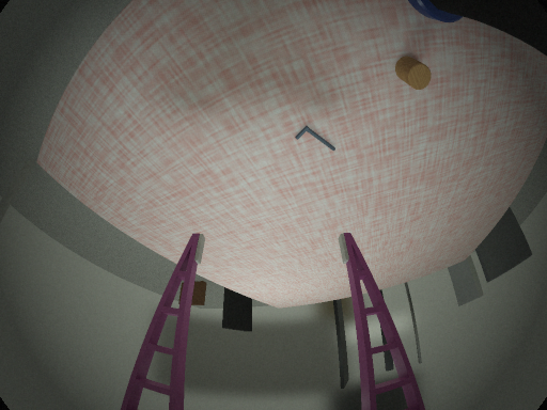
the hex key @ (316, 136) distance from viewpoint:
24.5 centimeters
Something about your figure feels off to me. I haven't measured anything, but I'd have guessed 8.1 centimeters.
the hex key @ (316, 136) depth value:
24.5 centimeters
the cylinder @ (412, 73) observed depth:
14.6 centimeters
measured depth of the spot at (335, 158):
28 centimeters
